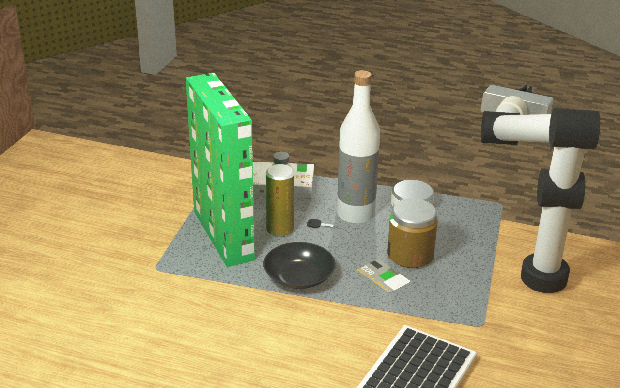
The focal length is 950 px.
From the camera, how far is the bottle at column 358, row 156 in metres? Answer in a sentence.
The distance from the camera to the bottle at column 358, row 156 is 1.8 m.
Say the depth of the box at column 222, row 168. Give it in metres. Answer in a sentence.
The distance between the lens and the box at column 222, row 168 is 1.6 m.
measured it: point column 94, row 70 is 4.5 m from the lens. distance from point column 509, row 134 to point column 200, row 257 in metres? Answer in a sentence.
Between point column 509, row 134 and point column 200, row 257, the distance is 0.6 m.
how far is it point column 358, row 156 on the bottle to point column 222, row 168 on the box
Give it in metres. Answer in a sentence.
Going straight from point column 358, row 156 on the bottle to point column 222, row 168 on the box covers 0.3 m.
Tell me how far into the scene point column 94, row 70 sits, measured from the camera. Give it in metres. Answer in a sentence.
Along the camera's viewing axis, point column 94, row 70 is 4.5 m out.
